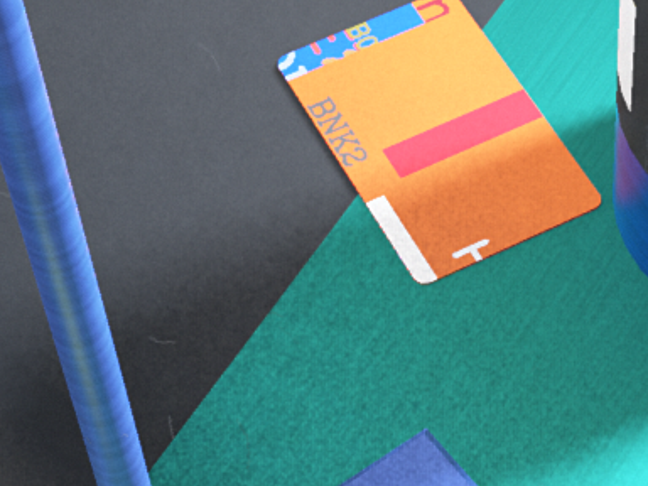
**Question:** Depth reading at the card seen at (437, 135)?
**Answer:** 24 inches

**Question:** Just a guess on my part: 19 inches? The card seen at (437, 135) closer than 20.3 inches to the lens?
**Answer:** no

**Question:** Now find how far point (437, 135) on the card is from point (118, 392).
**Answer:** 8.2 inches

